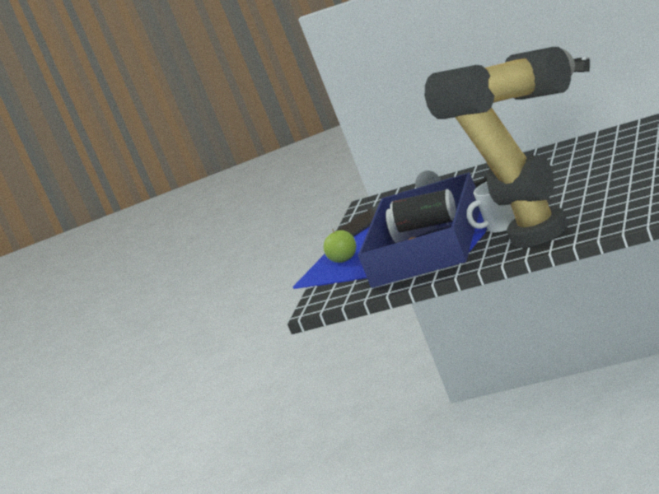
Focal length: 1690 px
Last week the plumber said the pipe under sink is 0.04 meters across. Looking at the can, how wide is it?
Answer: About 0.06 meters.
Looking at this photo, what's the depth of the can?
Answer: About 3.38 meters.
